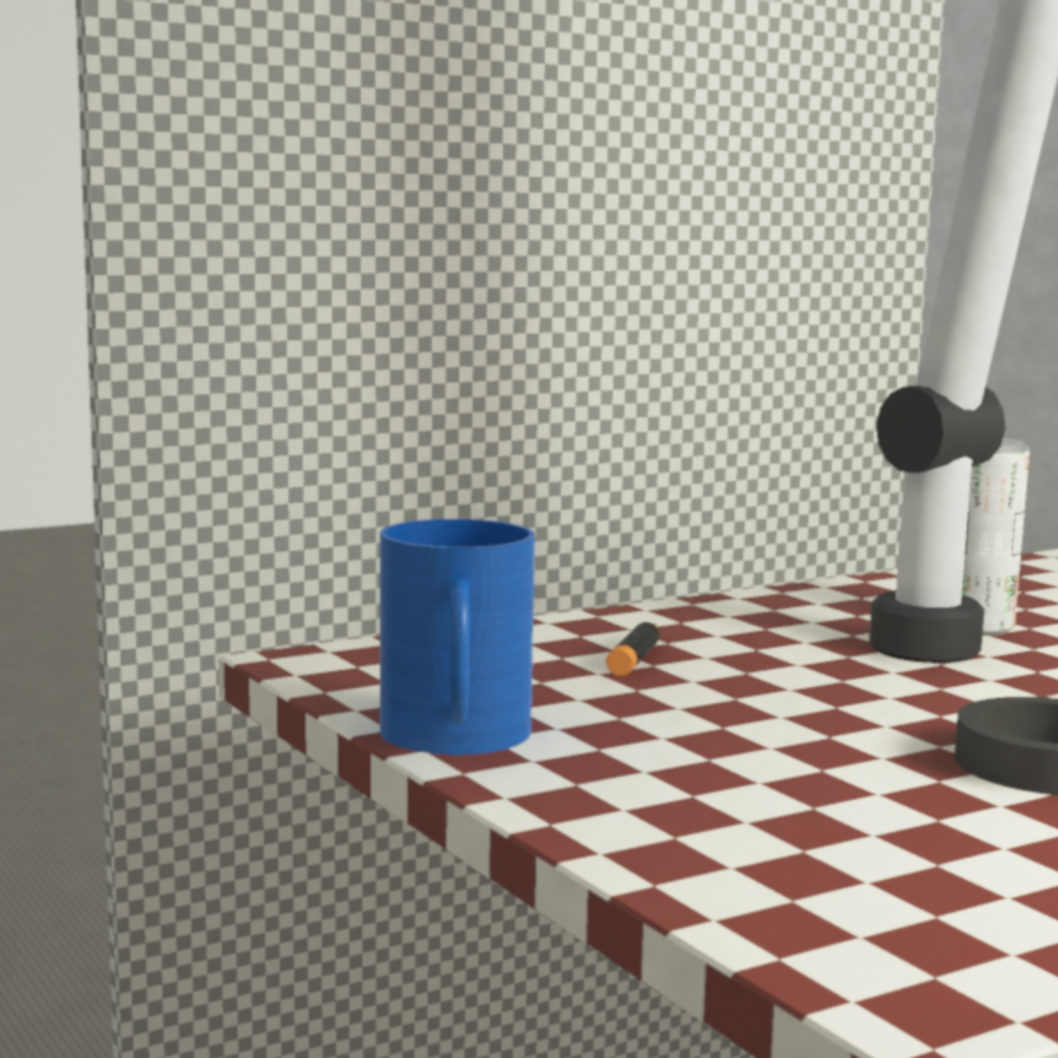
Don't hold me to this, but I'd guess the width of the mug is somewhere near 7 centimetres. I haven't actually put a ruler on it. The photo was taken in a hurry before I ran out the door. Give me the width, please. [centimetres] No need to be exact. 8
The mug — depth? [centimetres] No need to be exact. 88
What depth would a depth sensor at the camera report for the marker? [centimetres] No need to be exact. 109
